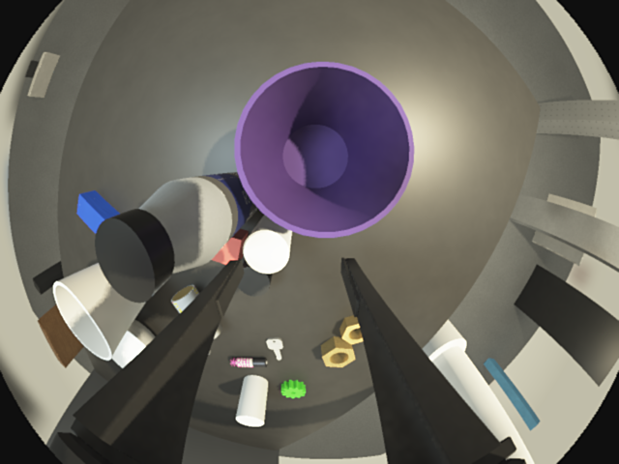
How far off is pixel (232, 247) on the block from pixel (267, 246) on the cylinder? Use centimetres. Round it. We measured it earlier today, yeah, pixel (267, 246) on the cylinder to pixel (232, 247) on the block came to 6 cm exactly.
6 cm

